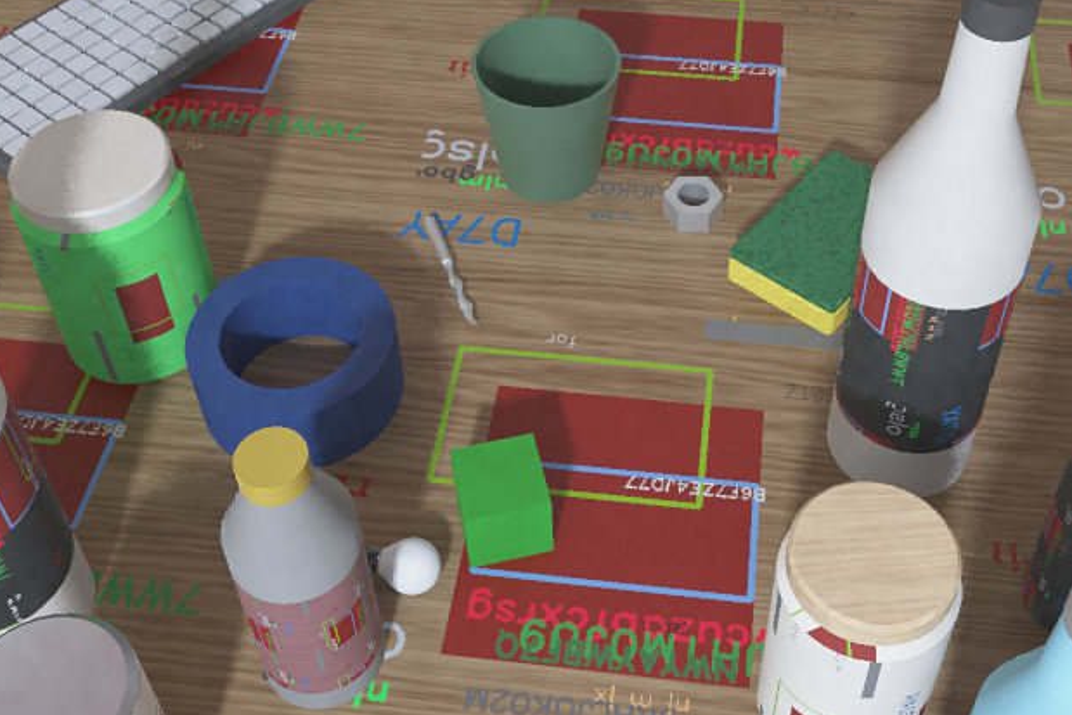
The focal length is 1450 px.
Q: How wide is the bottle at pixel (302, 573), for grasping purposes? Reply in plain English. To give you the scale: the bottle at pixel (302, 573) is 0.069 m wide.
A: The span of the bottle at pixel (302, 573) from edge to edge is 0.069 m.
